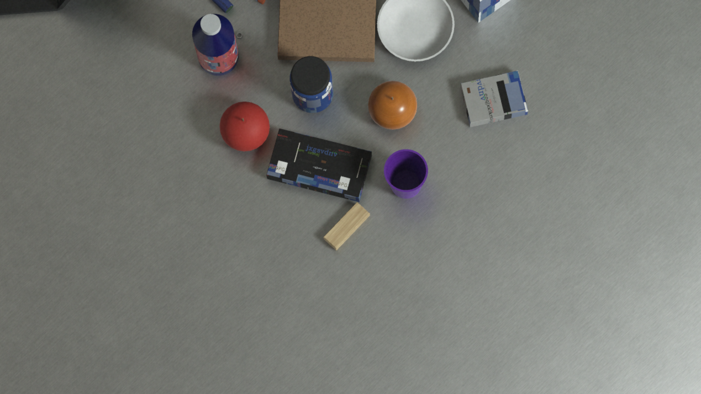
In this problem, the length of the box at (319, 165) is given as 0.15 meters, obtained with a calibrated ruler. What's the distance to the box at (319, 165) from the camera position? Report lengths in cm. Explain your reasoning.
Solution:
True size = 15.0 cm (given)
Endpoints: (272, 153), (366, 177)
Size in pixels = sqrt((366 - 272)**2 + (177 - 153)**2) = 97 px
Focal length ~ 2860 px
Depth = focal length * true size / size in pixels = 2860 * 15.0 / 97 = 442.3 cm
